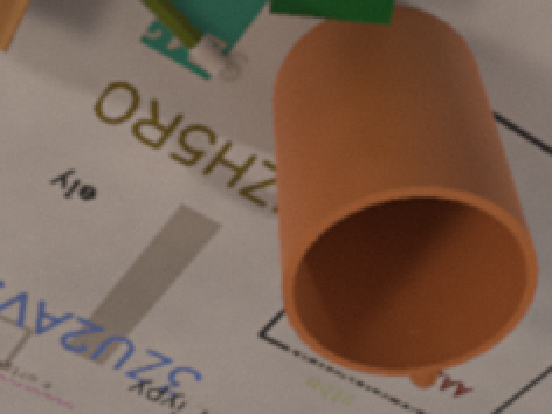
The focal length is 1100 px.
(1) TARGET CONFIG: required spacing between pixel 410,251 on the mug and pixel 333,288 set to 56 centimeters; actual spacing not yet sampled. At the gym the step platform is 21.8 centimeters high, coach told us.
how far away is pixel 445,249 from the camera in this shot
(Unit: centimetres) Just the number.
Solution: 35.6
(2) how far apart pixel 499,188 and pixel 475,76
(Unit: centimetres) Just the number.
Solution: 6.5
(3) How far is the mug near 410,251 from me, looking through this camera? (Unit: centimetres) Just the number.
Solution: 36.3
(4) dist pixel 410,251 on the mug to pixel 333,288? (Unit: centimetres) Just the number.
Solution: 3.5
